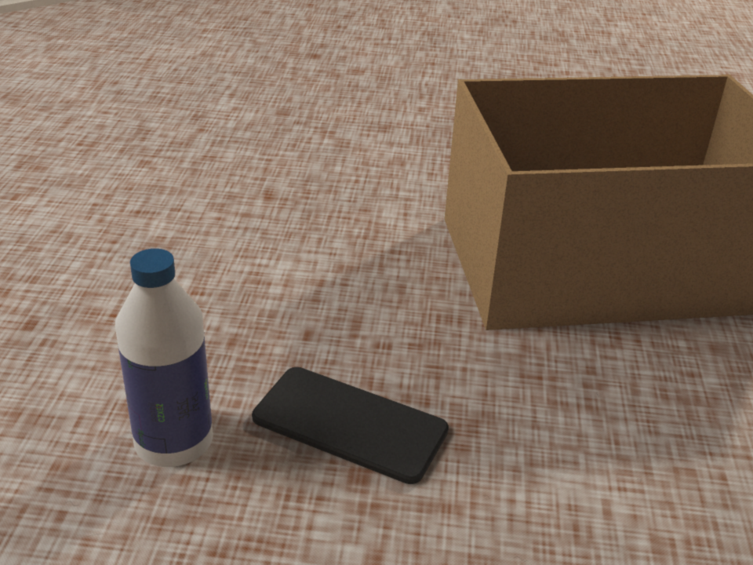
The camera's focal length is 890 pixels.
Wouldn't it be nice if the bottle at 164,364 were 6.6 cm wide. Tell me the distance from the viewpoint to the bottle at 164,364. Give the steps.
Physical size ~ 6.1 cm
Edges: (121, 361), (206, 353)
Size in pixels = sqrt((206 - 121)**2 + (361 - 353)**2) = 85 px
Depth = focal length * physical size / size in pixels = 890 * 6.1 / 85 = 63.9 cm
